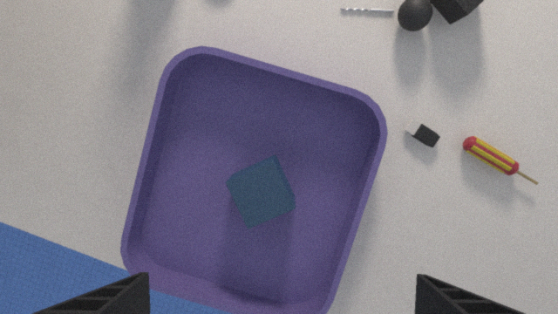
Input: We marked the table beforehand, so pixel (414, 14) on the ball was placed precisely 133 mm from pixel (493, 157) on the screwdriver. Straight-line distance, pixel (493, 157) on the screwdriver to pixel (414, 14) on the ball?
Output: 133 mm
